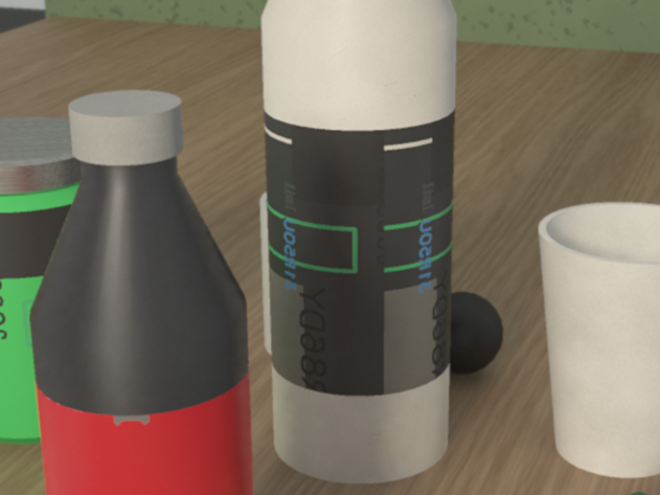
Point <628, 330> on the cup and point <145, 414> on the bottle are 234 millimetres apart.
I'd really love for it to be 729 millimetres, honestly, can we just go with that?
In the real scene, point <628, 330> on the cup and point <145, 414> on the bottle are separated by 234 millimetres, point to point.
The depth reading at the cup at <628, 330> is 530 millimetres.
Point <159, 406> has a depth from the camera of 365 millimetres.
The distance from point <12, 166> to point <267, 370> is 176 millimetres.
